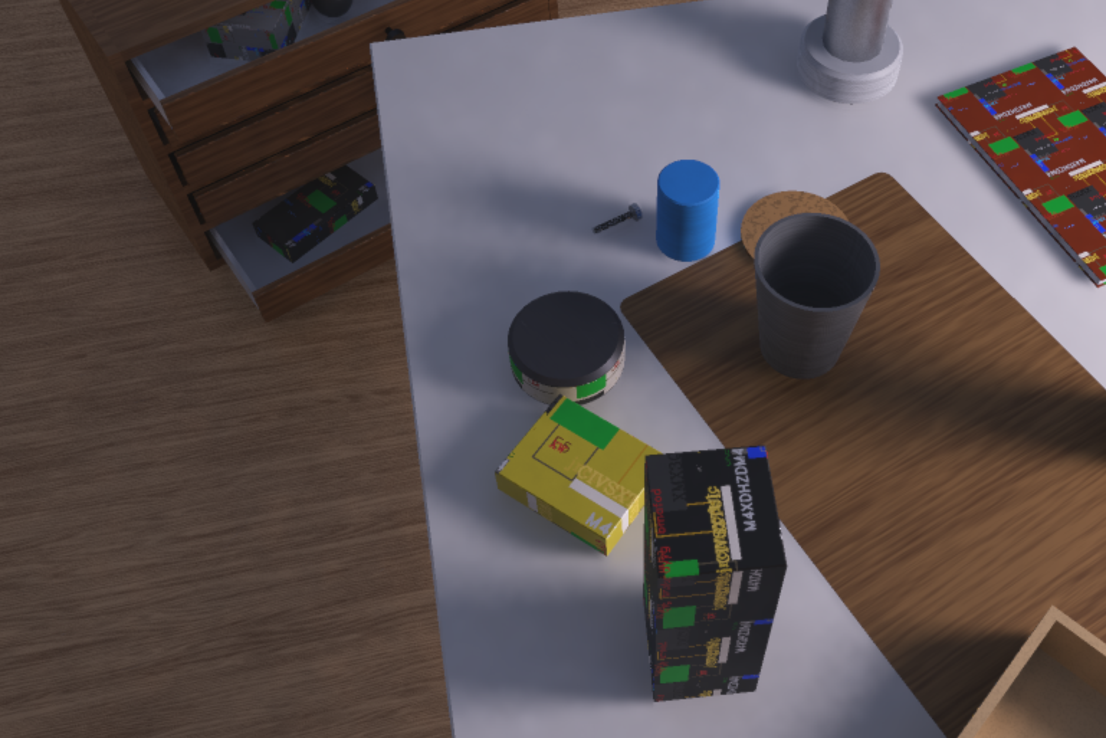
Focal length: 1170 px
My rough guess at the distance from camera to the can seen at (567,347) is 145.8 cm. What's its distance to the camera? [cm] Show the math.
True size ≈ 8.3 cm
Edge pixels: (508, 348), (623, 348)
Apparent size = 623 − 508 = 115 px
Depth = focal length × true size ÷ apparent size = 1170 × 8.3 ÷ 115 = 84.4 cm
